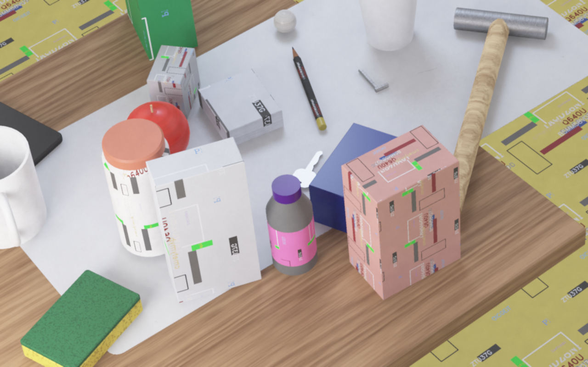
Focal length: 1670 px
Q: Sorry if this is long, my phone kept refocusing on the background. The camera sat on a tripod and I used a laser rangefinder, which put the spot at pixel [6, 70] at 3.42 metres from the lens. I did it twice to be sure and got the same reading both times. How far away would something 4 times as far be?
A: 13.68 metres.
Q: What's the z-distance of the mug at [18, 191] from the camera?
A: Approx. 1.79 metres.
